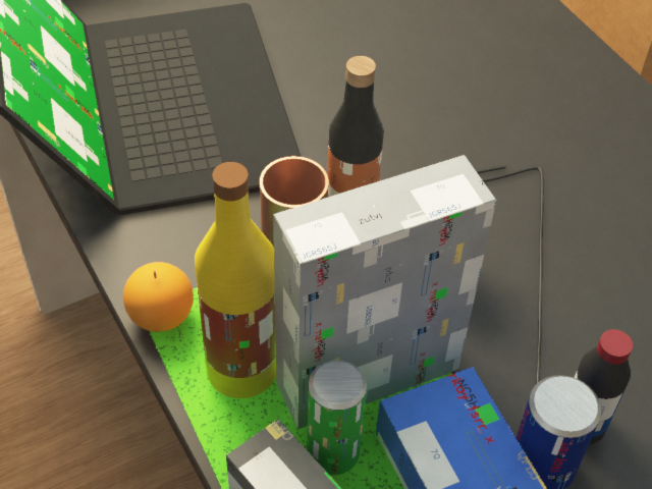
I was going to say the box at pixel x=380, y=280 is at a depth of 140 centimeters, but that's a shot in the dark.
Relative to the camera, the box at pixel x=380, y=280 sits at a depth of 96.2 centimeters.
